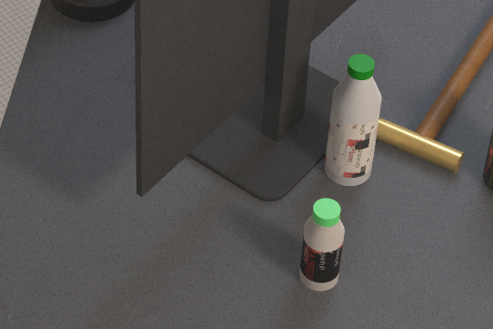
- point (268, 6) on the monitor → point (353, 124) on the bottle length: 0.17 m
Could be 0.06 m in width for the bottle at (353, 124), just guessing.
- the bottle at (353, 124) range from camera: 1.78 m
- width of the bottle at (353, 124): 0.05 m
